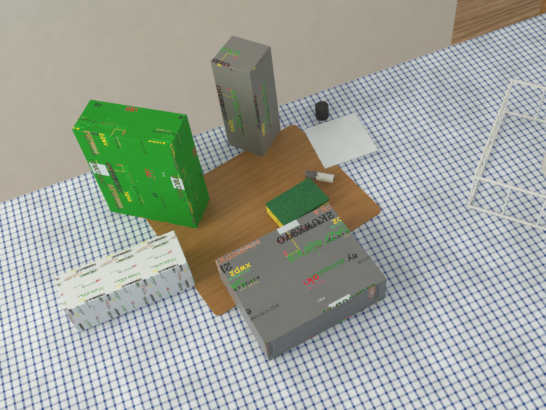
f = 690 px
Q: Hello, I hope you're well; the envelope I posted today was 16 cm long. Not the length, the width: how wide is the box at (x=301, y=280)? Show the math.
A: Distance from the camera ≈ 102.3 cm
Edge pixels: (240, 311), (361, 245)
Span in the image = √((361 - 240)² + (311 - 245)²) = 138 px
True span = distance from the camera · span in the image / focal length = 102.3 · 138 / 690 = 20.5 cm
